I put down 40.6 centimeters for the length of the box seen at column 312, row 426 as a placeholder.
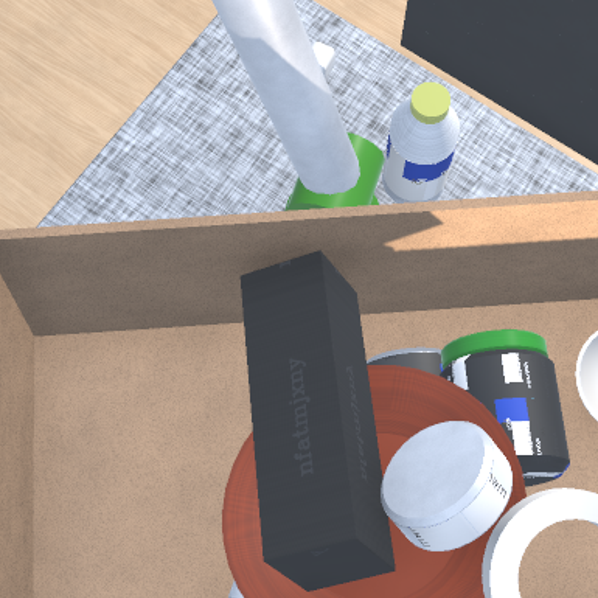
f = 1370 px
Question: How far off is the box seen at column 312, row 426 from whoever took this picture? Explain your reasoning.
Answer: Physical size ≈ 22.3 cm
Opposite edges: (286, 261), (332, 584)
Apparent size = √((332 - 286)² + (584 - 261)²) = 326 px
Depth = focal length · physical size / apparent size = 1370 · 22.3 / 326 = 93.7 cm
